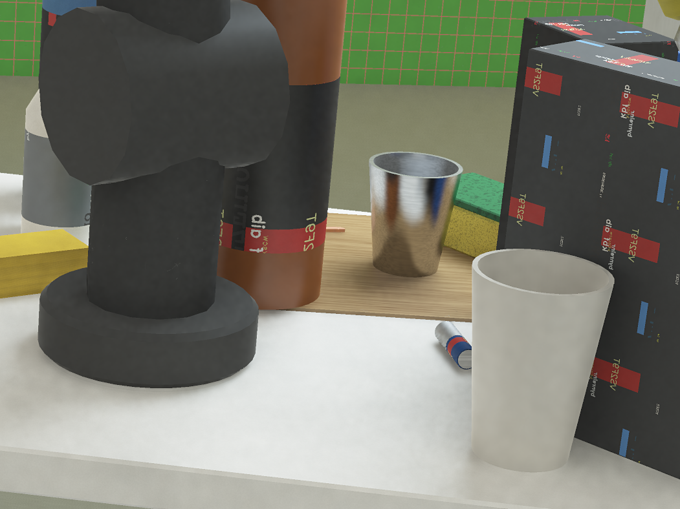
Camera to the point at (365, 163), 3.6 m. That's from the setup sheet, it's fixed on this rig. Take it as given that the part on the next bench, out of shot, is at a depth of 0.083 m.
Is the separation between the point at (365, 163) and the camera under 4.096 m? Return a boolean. True
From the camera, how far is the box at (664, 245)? Approx. 0.904 m
